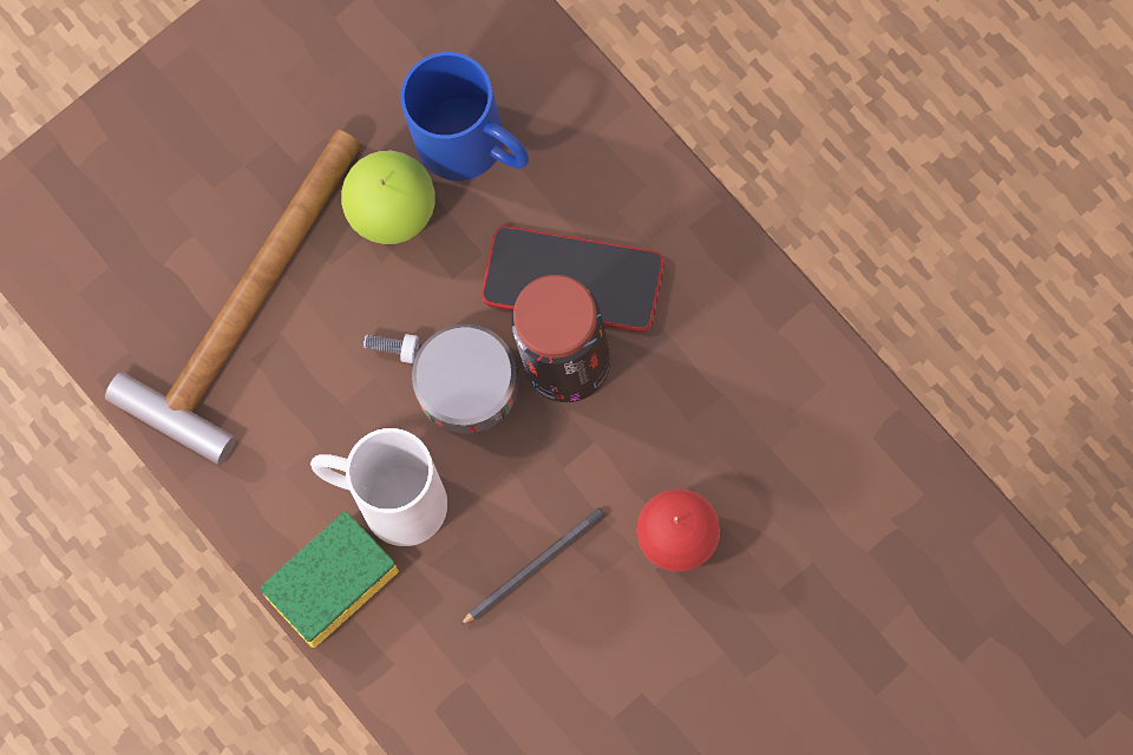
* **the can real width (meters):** 0.08
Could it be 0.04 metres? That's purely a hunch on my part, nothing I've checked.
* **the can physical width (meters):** 0.08
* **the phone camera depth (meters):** 3.29
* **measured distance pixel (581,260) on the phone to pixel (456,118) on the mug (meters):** 0.16
